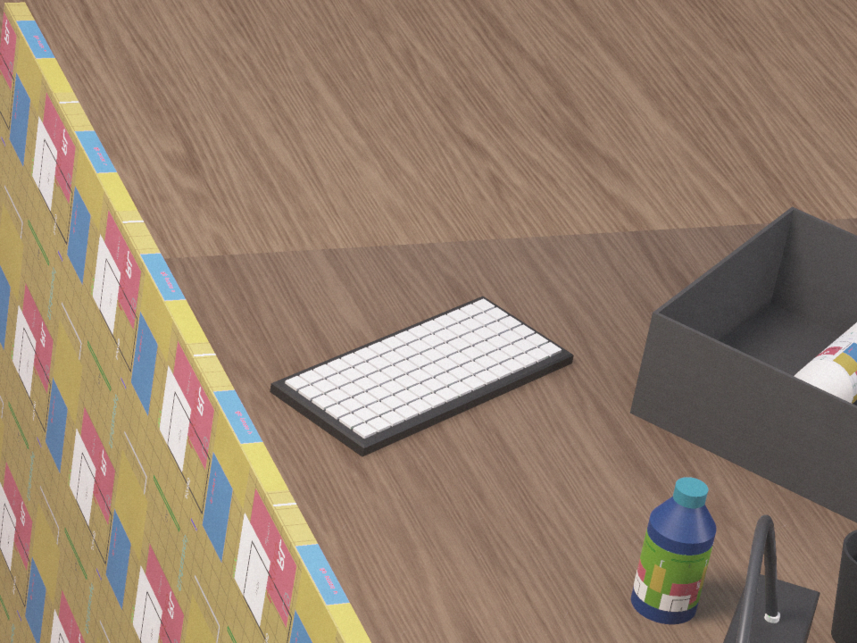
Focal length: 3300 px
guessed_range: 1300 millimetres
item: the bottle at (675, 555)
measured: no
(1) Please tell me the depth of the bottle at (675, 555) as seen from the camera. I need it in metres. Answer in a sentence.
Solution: It's about 2.97 metres away.
